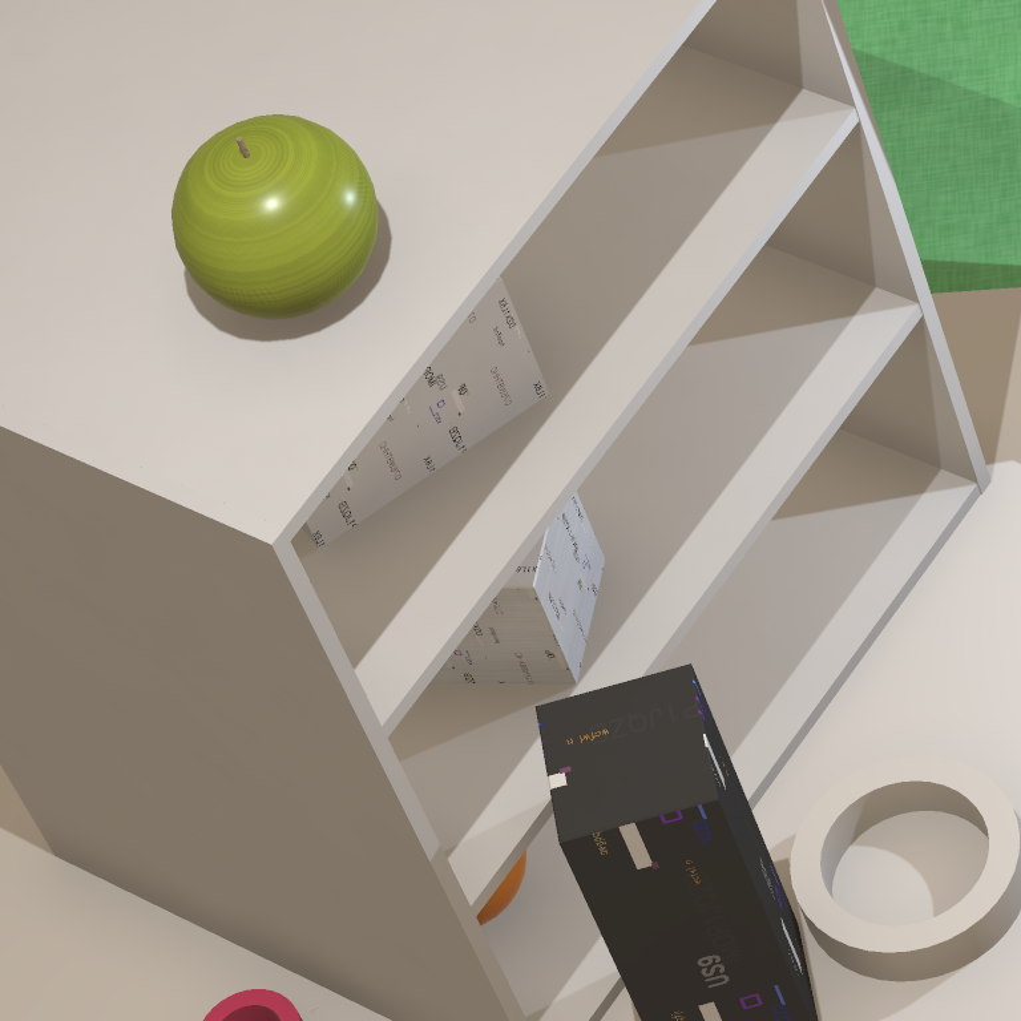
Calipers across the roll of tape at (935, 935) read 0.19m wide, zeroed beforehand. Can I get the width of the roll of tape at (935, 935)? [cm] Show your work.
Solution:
Actual size: about 19.0 cm, as given
Answer: 19.0 cm
